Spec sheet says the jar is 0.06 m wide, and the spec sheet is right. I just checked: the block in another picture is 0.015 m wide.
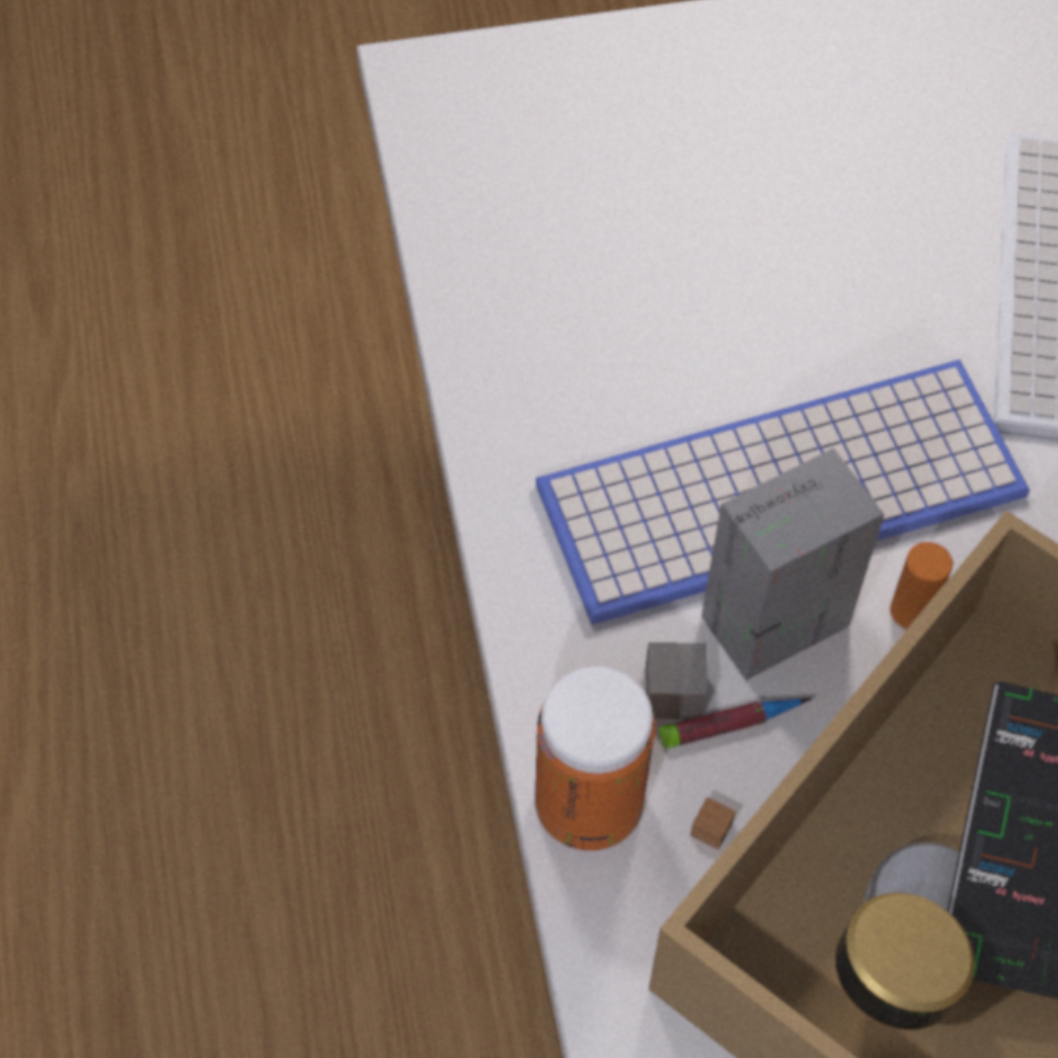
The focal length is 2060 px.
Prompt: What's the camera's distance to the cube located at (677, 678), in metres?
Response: Approximately 1.18 m

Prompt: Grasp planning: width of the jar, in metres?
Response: 0.06 m

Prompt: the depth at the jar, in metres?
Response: Approximately 1.06 m

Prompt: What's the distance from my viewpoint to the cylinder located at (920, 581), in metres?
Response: Approximately 1.19 m

